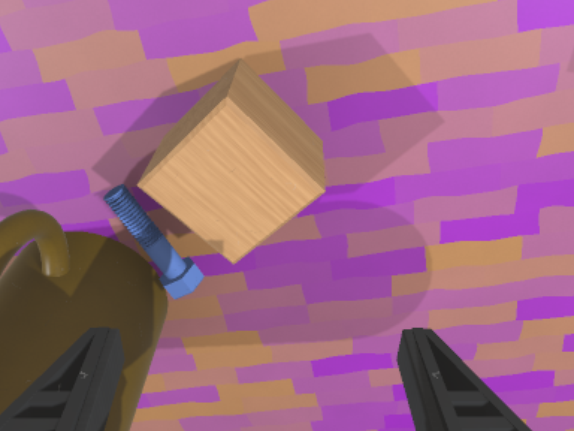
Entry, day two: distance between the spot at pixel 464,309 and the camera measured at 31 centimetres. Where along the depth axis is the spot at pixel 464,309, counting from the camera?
31 centimetres
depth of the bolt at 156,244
around 27.4 centimetres
